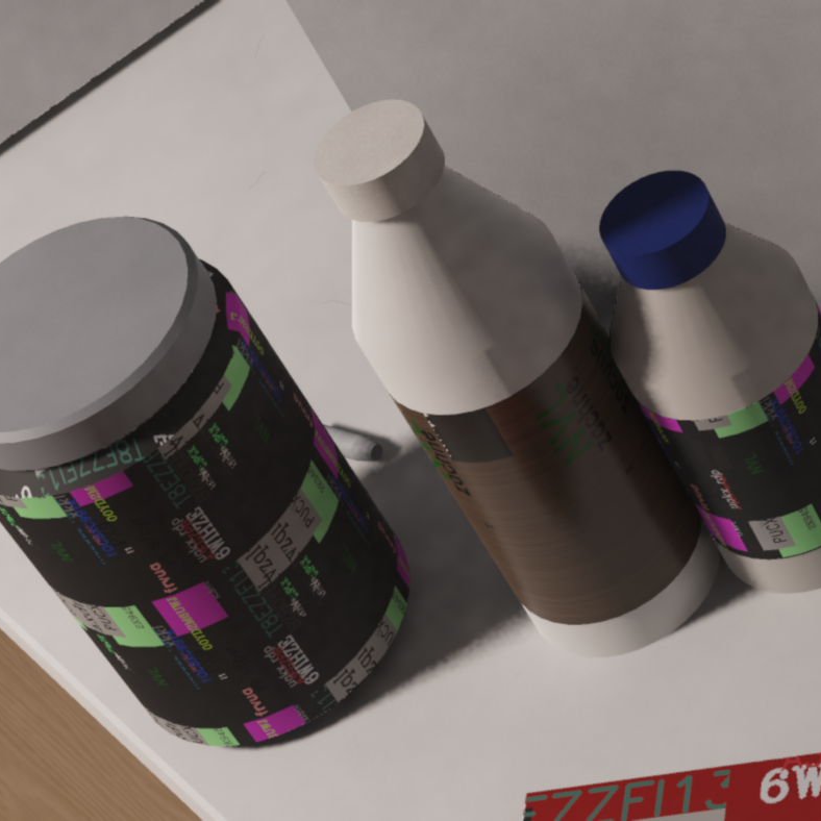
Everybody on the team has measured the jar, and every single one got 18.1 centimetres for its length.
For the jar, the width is 10.1 centimetres.
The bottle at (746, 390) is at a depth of 100.2 centimetres.
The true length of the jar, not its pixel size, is 18.1 centimetres.
